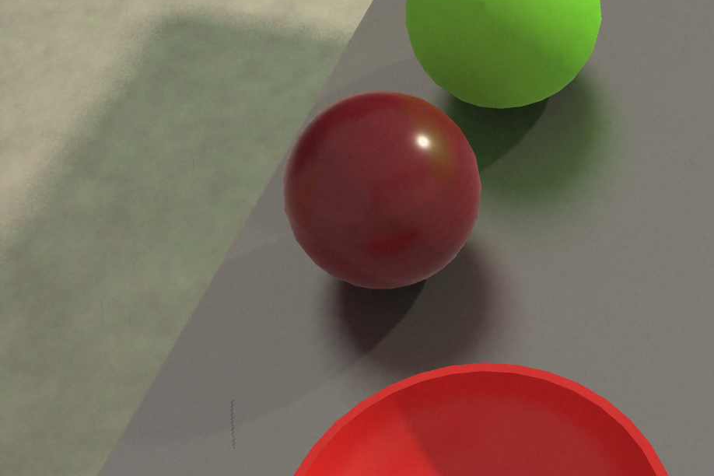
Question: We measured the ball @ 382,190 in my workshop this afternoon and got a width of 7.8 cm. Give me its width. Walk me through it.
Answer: Physical size ≈ 7.8 cm (as stated)
There's nothing to calculate: the width is 7.8 cm.
